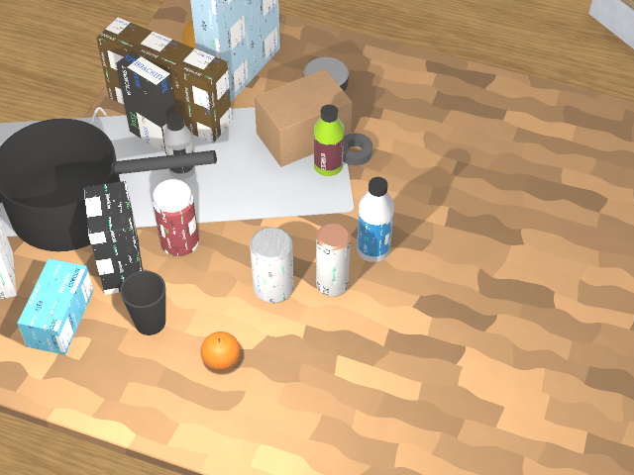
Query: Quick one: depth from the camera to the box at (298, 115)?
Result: 1.83 metres
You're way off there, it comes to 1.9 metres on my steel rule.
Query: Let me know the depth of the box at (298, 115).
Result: 1.9 metres
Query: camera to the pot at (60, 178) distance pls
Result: 1.93 metres
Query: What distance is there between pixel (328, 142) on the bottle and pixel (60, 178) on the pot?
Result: 0.5 metres
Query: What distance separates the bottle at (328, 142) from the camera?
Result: 1.87 metres
